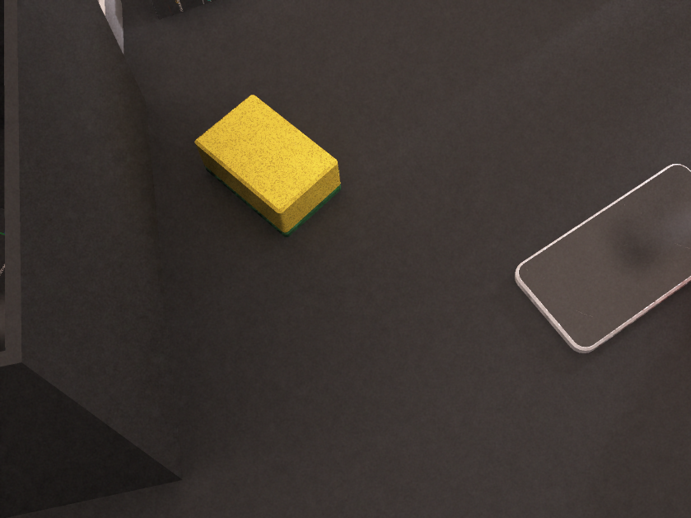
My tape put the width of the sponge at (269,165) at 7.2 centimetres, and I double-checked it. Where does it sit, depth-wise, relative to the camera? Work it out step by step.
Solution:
Physical size = 7.2 cm, as given
Edges: (240, 198), (297, 130)
Size in the image = sqrt((297 - 240)^2 + (198 - 130)^2) = 89 px
Focal length: about 760 px
Depth = focal length * physical size / size in the image = 760 * 7.2 / 89 = 61.5 cm
